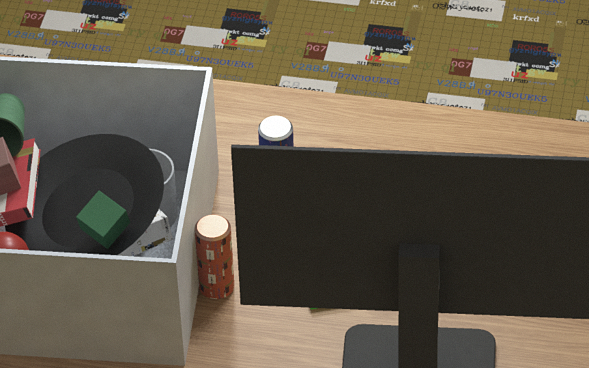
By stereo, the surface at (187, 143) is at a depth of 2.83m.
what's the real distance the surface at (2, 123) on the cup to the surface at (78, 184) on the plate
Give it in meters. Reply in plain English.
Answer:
It comes to 0.12m.
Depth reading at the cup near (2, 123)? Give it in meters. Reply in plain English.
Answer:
It's 2.79m away.
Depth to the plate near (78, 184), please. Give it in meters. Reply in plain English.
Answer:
The depth is 2.73m.
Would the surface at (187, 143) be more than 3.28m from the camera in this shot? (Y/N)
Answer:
N
